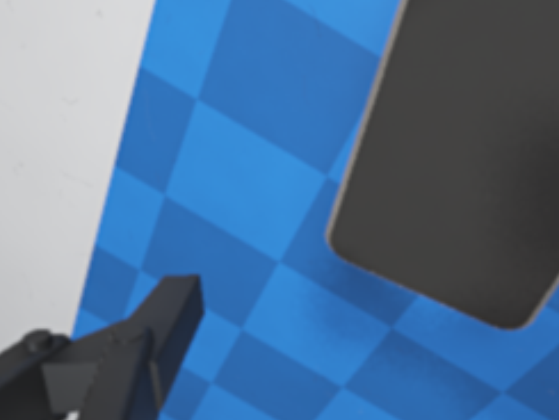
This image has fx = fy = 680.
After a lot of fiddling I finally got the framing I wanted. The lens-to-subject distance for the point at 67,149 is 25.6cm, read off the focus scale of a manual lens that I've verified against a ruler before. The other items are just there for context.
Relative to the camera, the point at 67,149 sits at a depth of 25.6cm.
